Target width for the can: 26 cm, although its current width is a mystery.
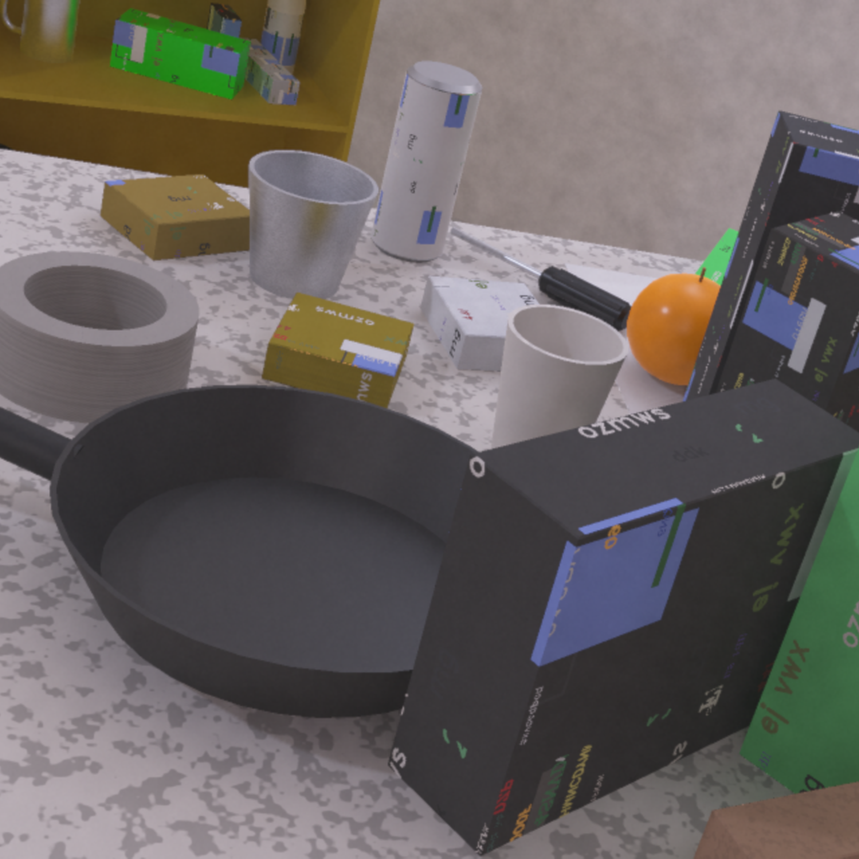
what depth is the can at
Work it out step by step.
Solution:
Real size ≈ 5.2 cm
Opposite edges: (389, 153), (462, 171)
Size in pixels = √((462 - 389)² + (171 - 153)²) = 75 px
Focal length ≈ 1650 px
Depth = focal length × real size / size in pixels = 1650 × 5.2 / 75 = 114.4 cm
